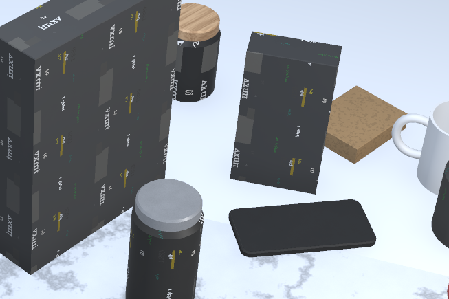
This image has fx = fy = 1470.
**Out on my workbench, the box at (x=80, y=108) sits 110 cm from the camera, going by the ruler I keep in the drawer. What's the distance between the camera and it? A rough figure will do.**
The depth is 110 cm.

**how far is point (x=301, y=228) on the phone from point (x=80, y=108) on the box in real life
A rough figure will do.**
I get 23 cm.

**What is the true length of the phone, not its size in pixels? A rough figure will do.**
11 cm.

